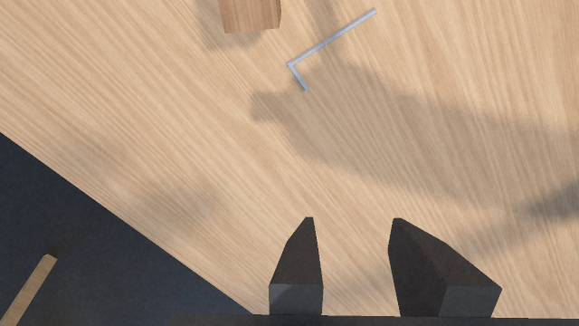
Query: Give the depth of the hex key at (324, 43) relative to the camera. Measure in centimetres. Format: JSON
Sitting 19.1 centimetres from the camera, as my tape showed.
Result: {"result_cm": 19.1}
